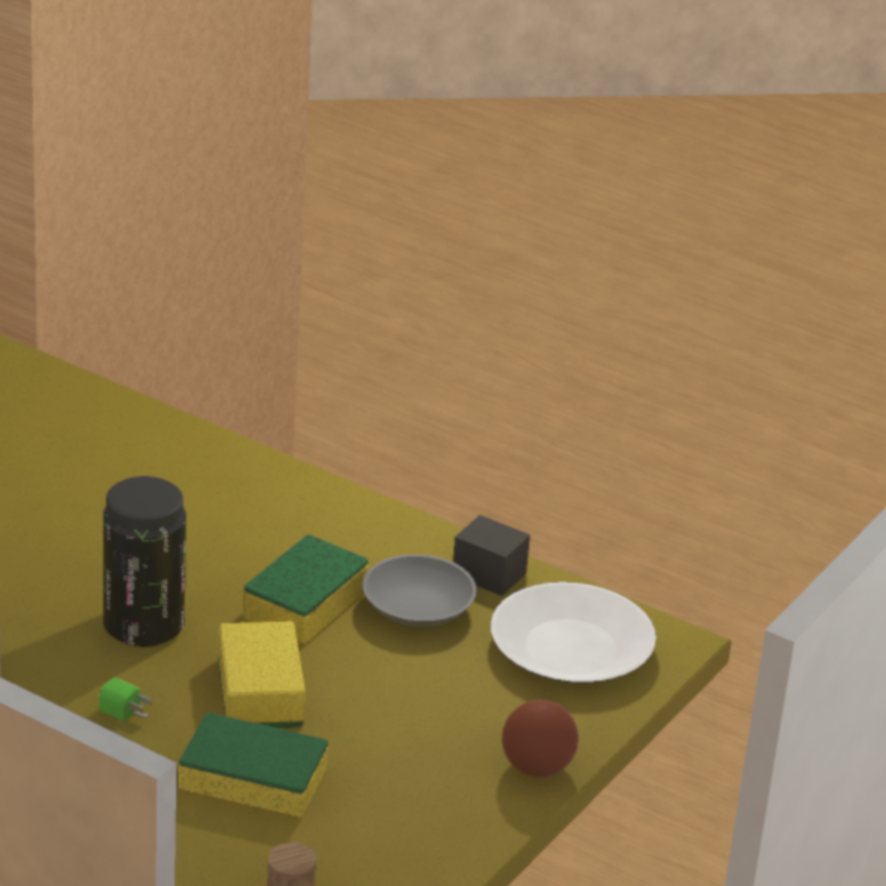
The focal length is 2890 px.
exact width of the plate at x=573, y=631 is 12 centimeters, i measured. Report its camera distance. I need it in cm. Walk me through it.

True size ≈ 12.0 cm (as stated)
Edges: (492, 632), (654, 632)
Apparent size = 654 - 492 = 162 px
Distance from the camera = focal length × true size / apparent size = 2890 × 12.0 / 162 = 214.1 cm
